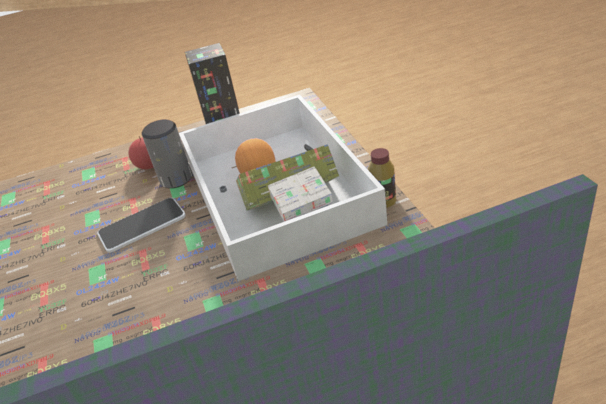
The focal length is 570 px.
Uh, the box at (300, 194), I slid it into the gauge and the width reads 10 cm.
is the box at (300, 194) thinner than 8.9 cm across No
